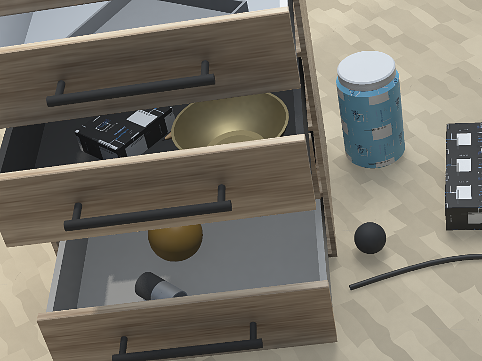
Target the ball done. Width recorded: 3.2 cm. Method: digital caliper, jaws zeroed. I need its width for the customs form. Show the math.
Actual size ≈ 3.2 cm, as given
Answer: 3.2 cm
